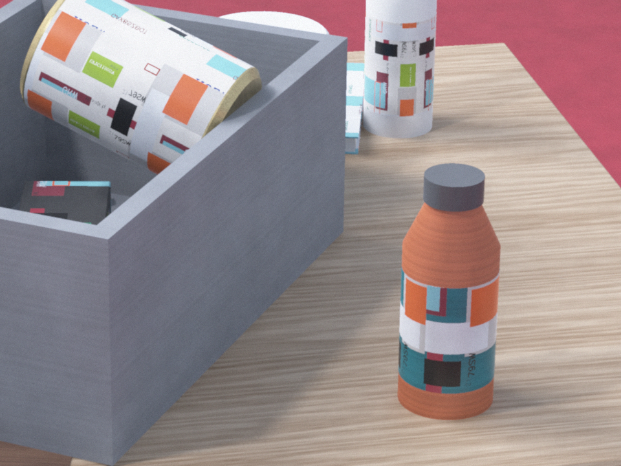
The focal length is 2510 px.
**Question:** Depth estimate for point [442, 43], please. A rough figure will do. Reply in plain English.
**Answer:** It's about 4.4 m away.

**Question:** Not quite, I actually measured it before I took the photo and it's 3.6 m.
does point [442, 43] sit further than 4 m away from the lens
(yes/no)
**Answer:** no

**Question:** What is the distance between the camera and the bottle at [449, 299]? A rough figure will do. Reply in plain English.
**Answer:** 1 m.

